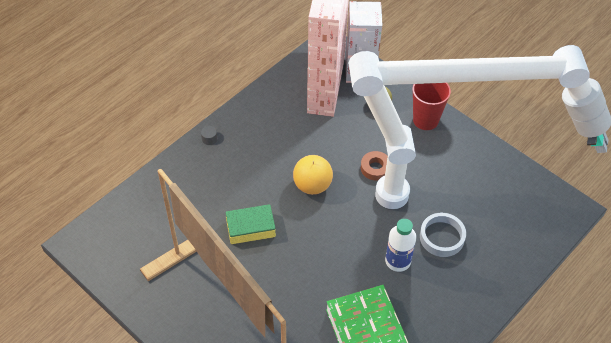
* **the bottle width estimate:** 0.05 m.
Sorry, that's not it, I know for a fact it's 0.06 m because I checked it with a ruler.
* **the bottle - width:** 0.06 m.
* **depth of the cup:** 2.28 m.
